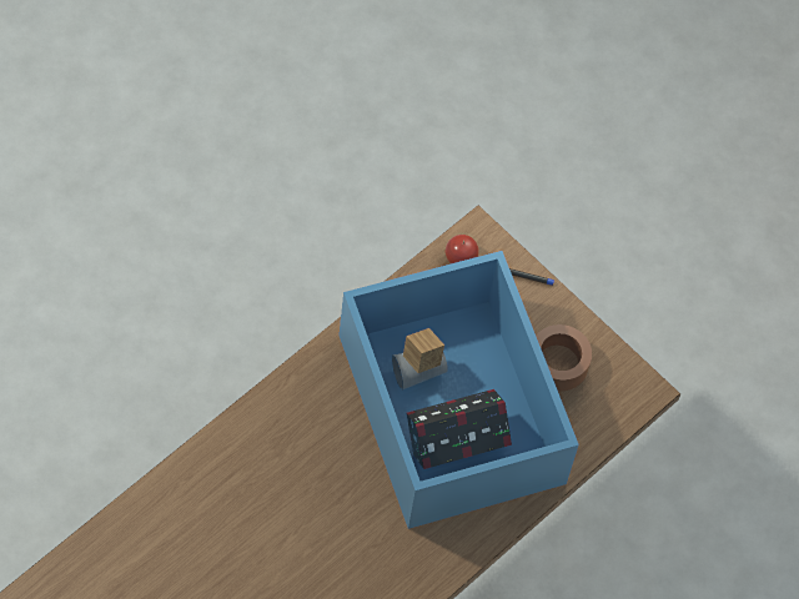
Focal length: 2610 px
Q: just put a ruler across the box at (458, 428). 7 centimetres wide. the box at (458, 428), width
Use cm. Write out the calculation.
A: Physical size ≈ 7.0 cm, as given
So the width is 7.0 cm.
